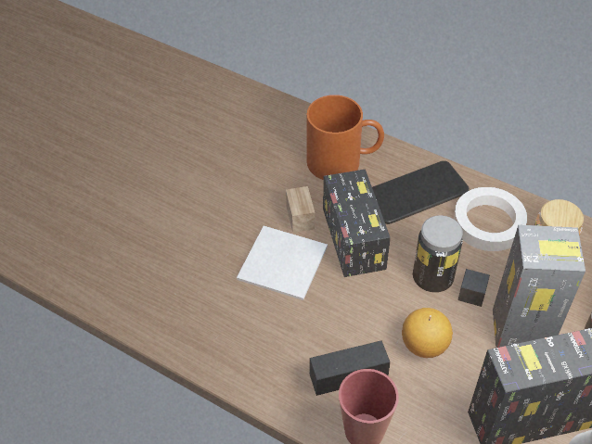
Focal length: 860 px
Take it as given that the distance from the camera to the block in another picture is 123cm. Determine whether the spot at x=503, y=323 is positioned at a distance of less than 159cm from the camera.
yep
